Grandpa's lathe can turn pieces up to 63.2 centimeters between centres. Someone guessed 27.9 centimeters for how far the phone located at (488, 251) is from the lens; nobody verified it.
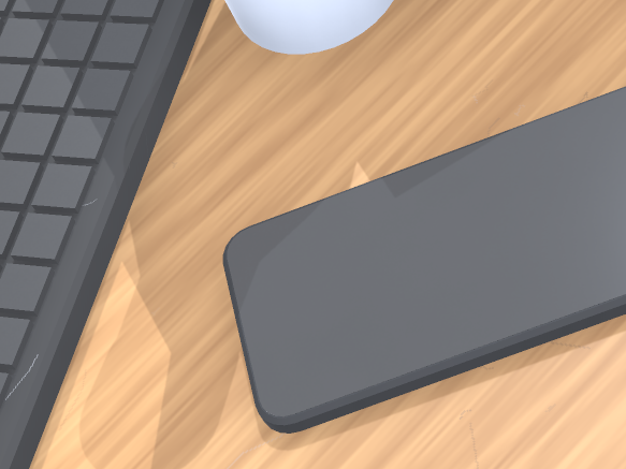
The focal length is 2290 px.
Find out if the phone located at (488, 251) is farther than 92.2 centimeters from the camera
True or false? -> False.
